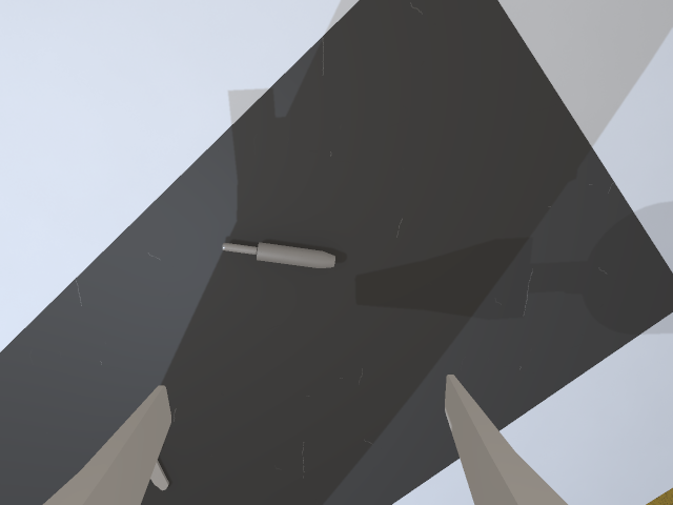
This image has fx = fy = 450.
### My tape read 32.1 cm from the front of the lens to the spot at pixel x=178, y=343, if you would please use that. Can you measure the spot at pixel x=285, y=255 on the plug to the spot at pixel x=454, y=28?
Approx. 16.7 cm.

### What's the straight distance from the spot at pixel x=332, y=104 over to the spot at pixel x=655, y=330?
Approx. 29.6 cm.

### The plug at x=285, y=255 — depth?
Approx. 29 cm.

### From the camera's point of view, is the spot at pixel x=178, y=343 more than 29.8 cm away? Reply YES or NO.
YES.

